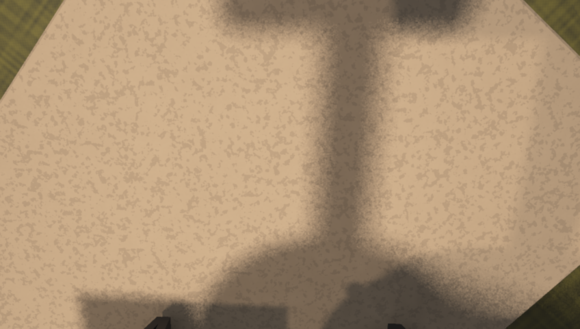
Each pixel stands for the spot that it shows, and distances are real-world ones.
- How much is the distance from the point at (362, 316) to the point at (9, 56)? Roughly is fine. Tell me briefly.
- It's about 6 inches.
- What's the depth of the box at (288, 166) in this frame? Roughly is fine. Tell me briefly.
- I'd estimate 5 inches.
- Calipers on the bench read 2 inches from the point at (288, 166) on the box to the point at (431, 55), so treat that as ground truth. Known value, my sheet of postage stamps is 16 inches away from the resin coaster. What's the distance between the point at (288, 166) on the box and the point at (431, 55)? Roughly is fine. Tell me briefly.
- That's given as 2 inches.
